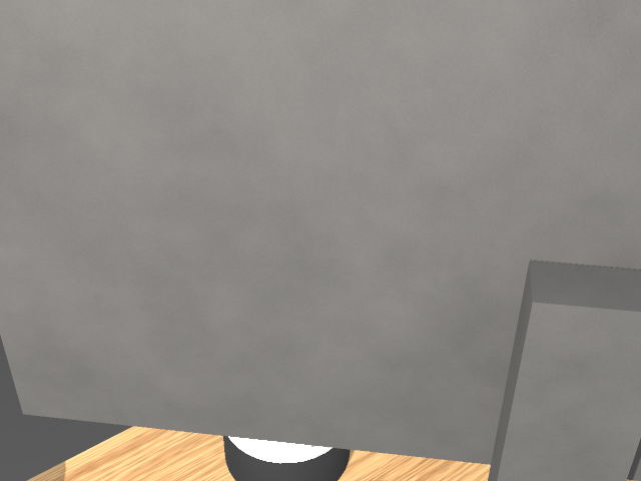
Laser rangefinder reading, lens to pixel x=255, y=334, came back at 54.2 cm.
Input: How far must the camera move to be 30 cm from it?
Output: 24.2 cm.
